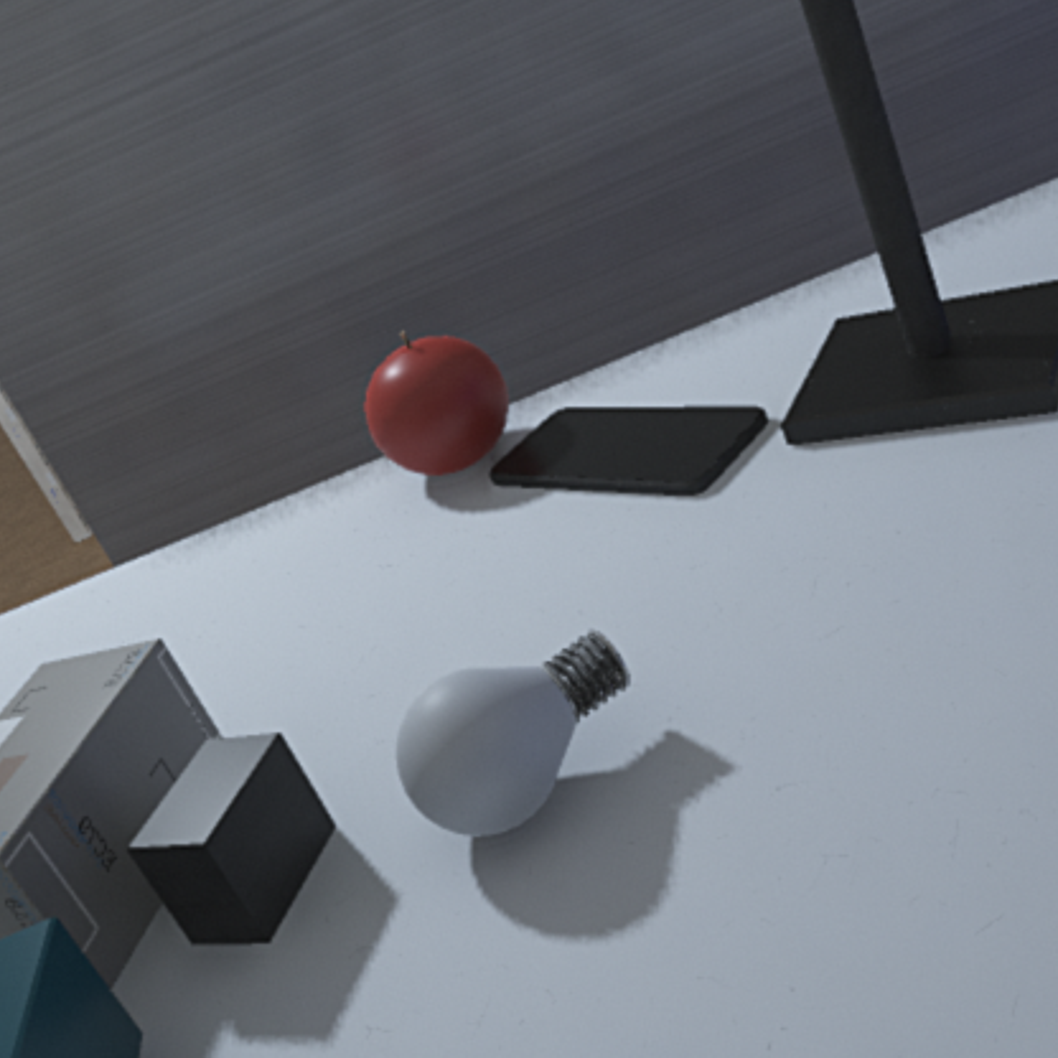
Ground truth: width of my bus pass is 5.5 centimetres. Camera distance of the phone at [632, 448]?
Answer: 69.7 centimetres
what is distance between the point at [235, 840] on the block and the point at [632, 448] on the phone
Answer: 30.2 centimetres
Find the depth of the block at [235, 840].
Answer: 47.7 centimetres
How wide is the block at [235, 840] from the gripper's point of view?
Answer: 6 centimetres
